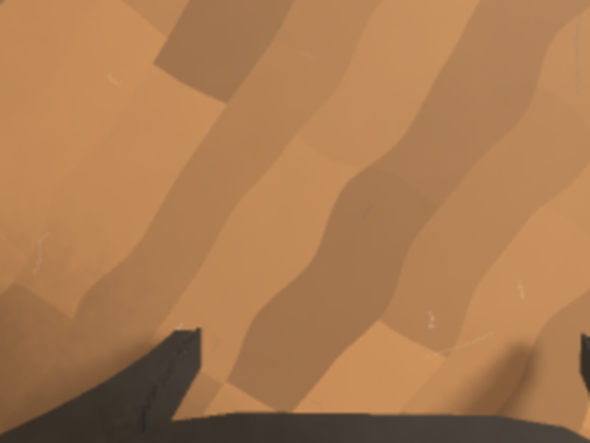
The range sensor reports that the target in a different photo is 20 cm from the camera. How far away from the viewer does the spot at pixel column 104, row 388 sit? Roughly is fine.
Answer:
12 cm.
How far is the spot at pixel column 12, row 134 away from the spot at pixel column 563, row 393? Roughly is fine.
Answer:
11 cm.
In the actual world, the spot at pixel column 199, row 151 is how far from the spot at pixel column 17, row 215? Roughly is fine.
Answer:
4 cm.
